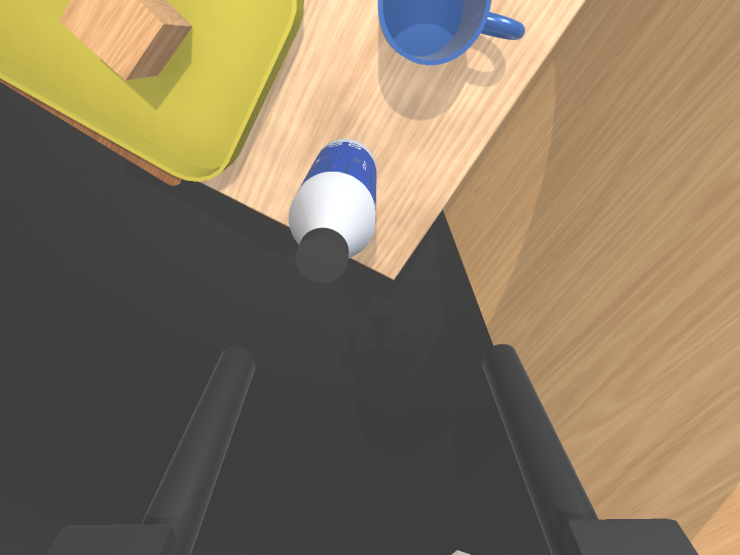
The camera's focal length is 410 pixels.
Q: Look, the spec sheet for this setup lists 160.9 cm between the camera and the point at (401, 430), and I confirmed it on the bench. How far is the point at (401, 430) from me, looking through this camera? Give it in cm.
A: 160.9 cm.
